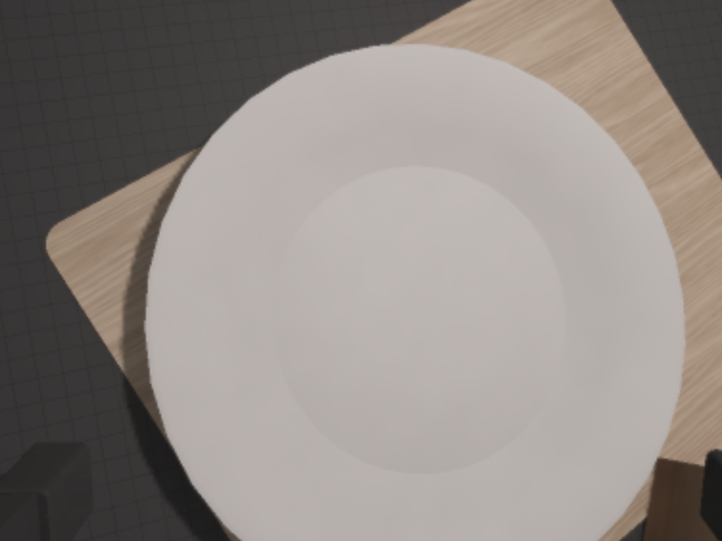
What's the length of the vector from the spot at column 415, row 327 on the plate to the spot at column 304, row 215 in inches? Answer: about 2.8 in
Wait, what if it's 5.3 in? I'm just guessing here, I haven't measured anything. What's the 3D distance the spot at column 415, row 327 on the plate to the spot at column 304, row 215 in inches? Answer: about 2.8 in
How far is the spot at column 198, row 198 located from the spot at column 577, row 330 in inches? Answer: about 7.4 in
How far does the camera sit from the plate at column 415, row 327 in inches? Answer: about 14.3 in
